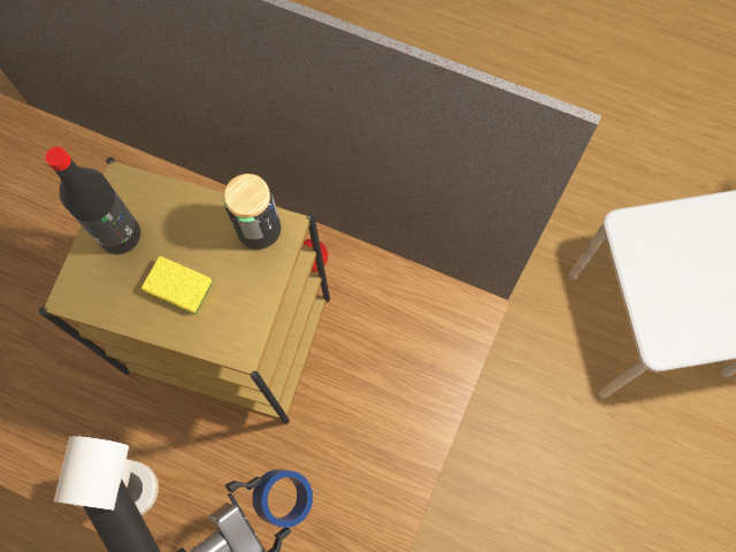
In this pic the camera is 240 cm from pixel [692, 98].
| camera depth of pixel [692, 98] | 240 cm |
